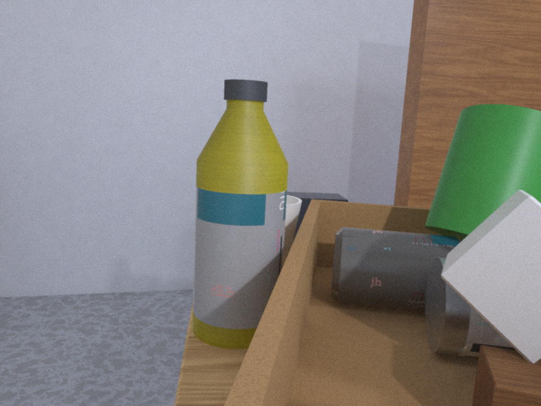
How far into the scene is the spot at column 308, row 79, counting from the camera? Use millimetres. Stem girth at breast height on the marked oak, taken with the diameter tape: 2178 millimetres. 2848
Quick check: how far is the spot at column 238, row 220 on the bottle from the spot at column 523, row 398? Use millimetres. 183
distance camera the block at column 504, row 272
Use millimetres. 234
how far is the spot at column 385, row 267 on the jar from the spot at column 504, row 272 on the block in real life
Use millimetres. 143
